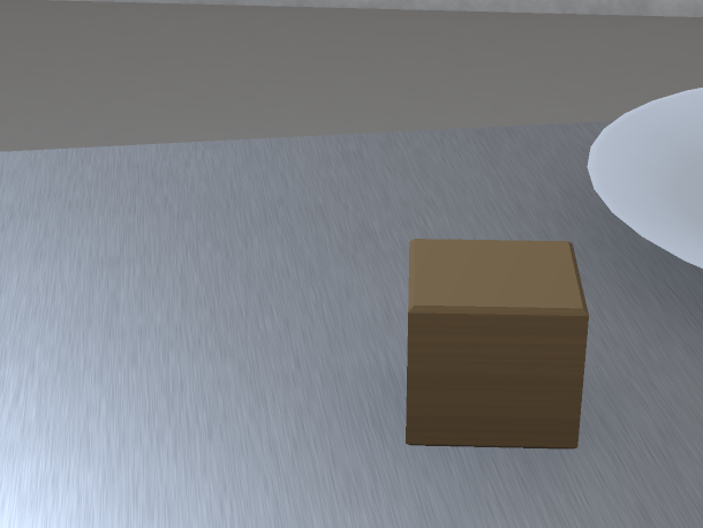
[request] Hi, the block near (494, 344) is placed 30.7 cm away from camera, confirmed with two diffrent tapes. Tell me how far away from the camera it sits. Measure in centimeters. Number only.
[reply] 30.7
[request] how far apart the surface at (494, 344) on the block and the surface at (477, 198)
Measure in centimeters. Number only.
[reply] 15
